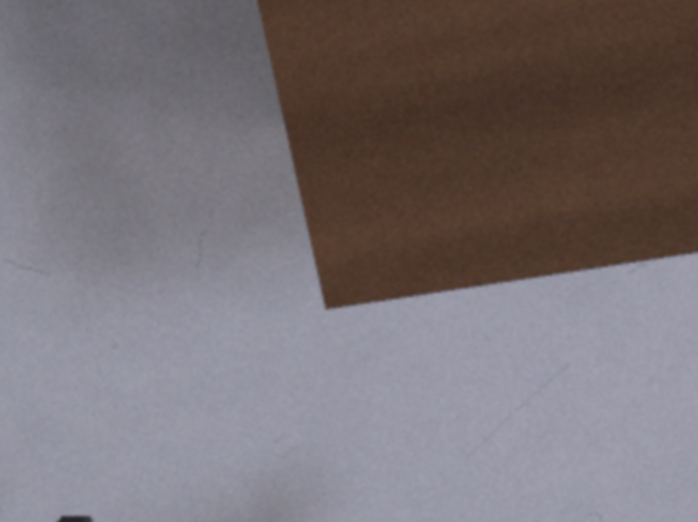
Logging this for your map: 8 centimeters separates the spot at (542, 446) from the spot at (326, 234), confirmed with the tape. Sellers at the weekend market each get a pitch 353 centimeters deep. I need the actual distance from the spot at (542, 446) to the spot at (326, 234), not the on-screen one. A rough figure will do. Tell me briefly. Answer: You said it's 8 centimeters.
